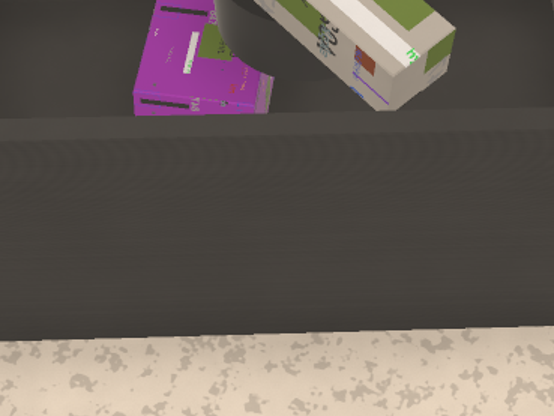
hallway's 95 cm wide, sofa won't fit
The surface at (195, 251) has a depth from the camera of 81.3 cm.
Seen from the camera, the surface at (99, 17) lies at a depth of 101.2 cm.
